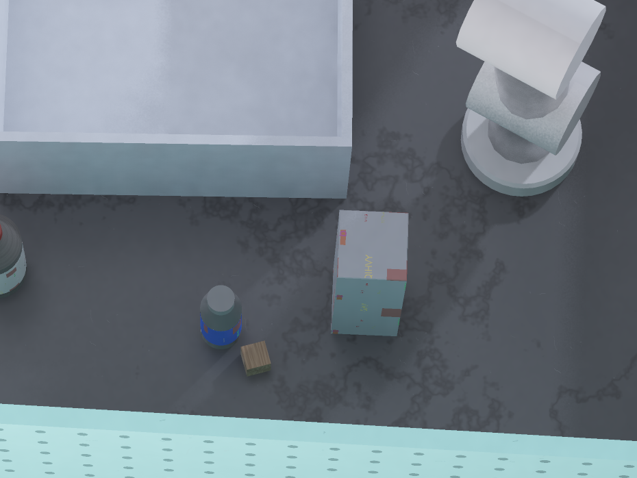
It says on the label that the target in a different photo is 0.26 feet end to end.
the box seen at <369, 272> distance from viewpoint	10.6 feet
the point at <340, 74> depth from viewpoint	11.2 feet
